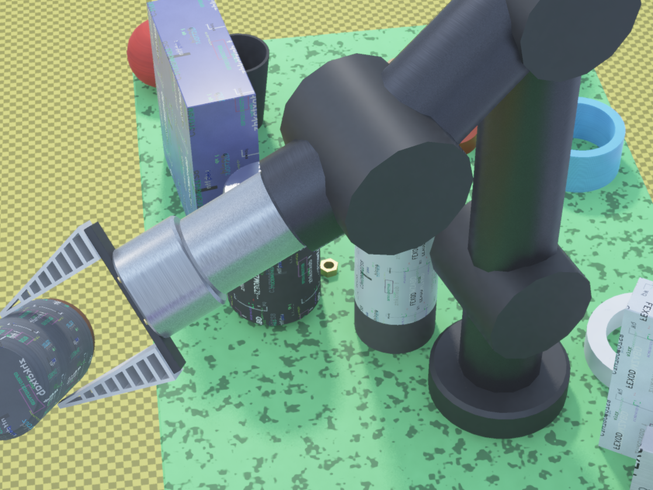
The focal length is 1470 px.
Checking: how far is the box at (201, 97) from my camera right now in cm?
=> About 131.6 centimeters.
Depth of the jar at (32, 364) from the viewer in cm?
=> It's roughly 96.4 centimeters from the lens.
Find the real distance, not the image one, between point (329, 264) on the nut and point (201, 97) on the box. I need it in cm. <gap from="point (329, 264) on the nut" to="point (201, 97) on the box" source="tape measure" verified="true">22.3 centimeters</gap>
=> 22.3 centimeters
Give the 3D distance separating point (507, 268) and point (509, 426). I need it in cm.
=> I get 16.9 centimeters.
